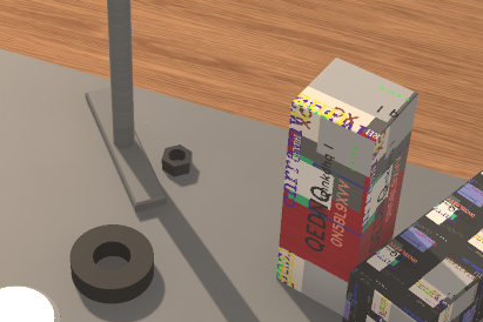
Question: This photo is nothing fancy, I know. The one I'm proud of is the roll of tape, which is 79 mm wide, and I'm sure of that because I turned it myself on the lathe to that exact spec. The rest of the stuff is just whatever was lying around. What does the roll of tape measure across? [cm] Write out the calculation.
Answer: True span ~ 7.9 cm (from the question)
No estimate is needed, so the answer is 7.9 cm.
